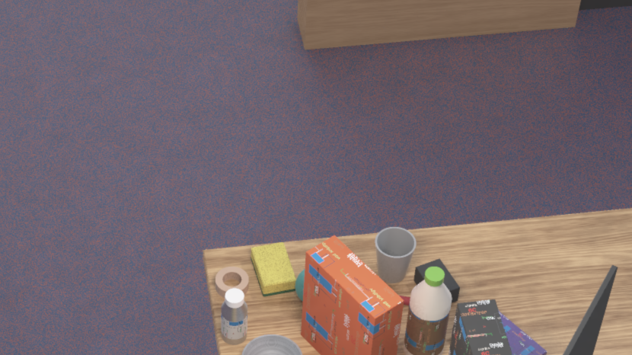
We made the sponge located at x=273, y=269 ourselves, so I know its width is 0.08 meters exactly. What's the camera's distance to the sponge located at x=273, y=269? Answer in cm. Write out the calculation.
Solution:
Physical size: about 8.0 cm, as given
Opposite edges: (256, 275), (290, 263)
Size in the image = sqrt((290 - 256)^2 + (275 - 263)^2) = 36 px
Focal length: about 1660 px
Depth = focal length * physical size / size in the image = 1660 * 8.0 / 36 = 368.9 cm
